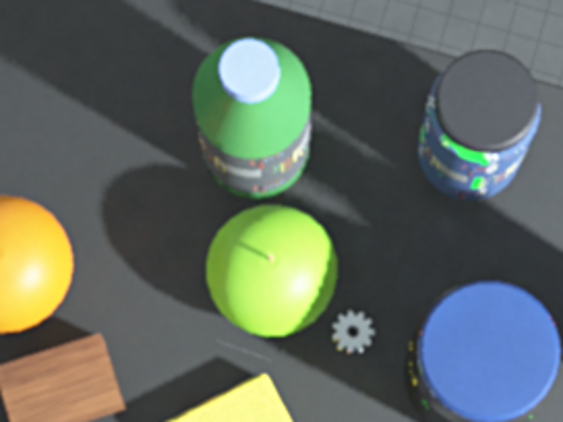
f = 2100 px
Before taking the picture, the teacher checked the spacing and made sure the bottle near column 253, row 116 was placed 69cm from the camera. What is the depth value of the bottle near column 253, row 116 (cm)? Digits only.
69

